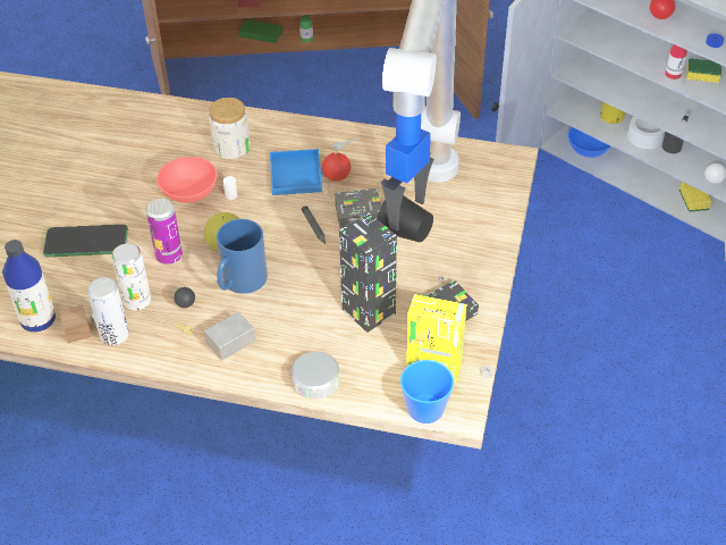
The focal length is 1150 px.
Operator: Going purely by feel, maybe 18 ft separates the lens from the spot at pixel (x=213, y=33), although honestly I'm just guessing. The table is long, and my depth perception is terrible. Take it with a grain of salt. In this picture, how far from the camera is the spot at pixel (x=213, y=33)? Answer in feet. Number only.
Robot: 12.9
